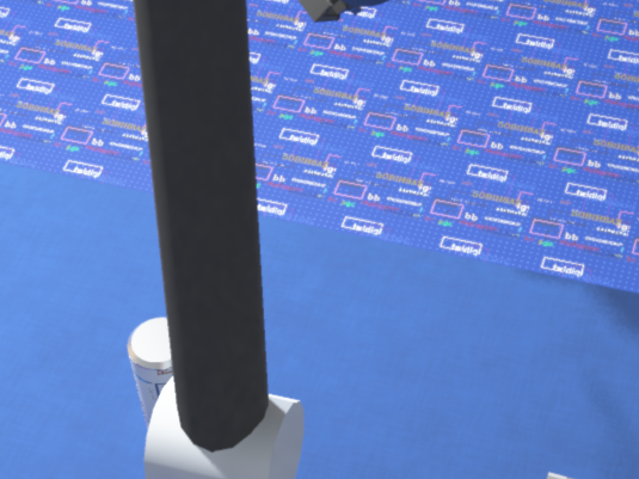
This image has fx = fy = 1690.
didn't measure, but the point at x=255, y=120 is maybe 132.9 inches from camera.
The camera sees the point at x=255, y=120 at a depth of 107.1 inches.
